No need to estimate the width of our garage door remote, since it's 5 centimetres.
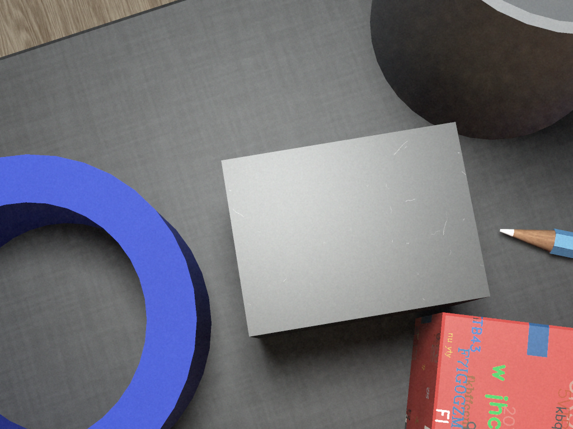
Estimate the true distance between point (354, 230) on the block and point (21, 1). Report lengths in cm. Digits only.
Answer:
112.7
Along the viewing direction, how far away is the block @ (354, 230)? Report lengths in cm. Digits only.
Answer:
26.1
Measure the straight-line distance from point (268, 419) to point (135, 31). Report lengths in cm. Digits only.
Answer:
15.3
